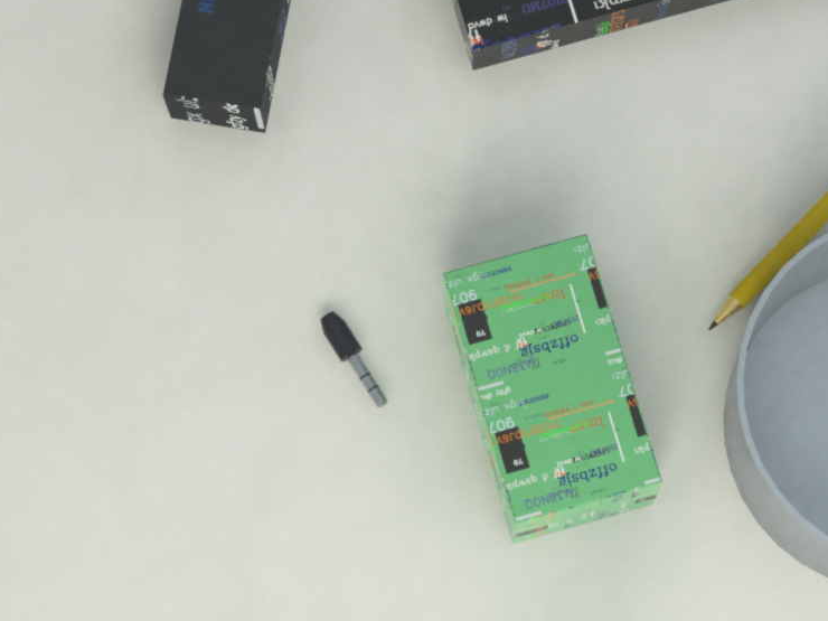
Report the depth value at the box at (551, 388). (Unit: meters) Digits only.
1.27

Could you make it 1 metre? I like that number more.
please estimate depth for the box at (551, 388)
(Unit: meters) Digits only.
1.27

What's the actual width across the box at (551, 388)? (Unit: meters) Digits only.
0.07

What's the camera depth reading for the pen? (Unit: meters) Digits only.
1.35

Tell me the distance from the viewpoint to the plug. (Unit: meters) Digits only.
1.34

